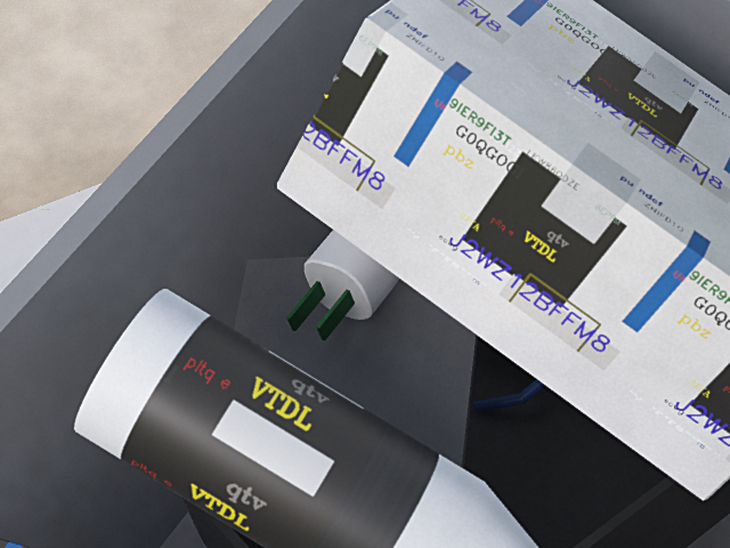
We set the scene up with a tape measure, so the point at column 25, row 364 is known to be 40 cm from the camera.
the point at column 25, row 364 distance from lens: 40 cm
